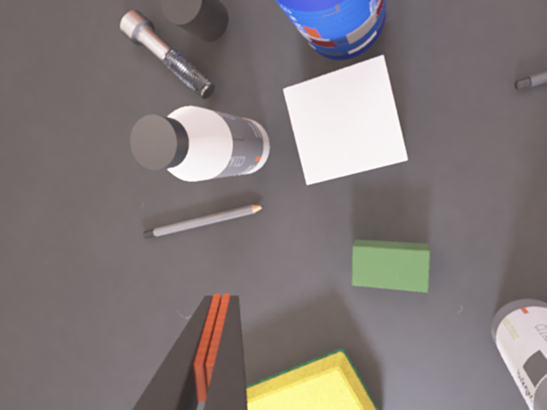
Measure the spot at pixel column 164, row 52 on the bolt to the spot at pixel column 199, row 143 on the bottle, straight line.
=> Roughly 0.143 m in a straight line.
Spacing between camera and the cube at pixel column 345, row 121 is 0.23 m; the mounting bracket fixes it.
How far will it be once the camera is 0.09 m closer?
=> It works out to 0.14 m.
